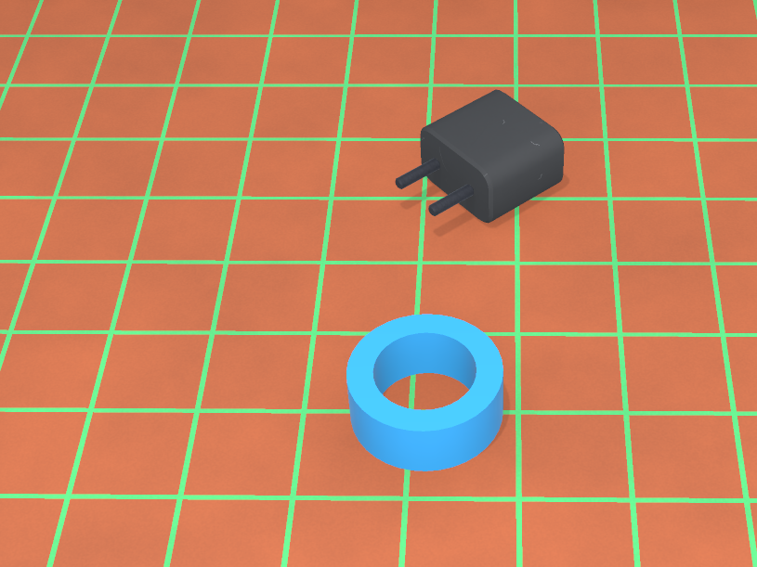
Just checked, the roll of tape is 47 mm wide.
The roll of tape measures 47 mm across.
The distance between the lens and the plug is 532 mm.
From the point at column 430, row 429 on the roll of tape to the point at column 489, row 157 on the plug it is 119 mm.
